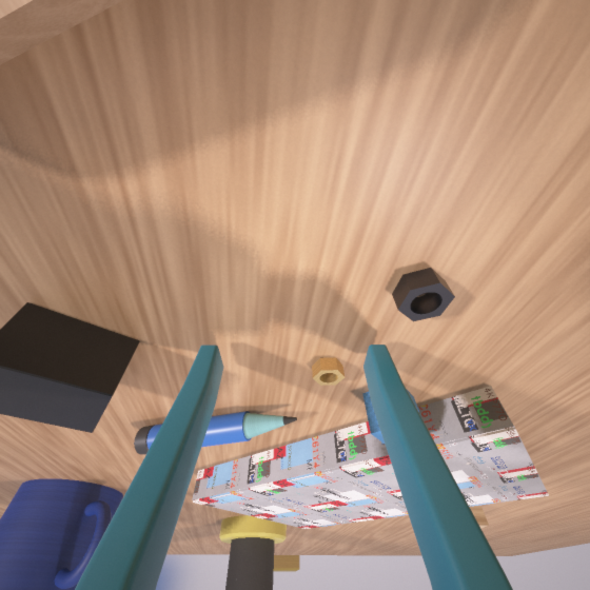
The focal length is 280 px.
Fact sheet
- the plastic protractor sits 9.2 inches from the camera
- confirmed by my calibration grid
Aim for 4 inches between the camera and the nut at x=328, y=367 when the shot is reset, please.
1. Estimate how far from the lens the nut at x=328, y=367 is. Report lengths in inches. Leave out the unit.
5
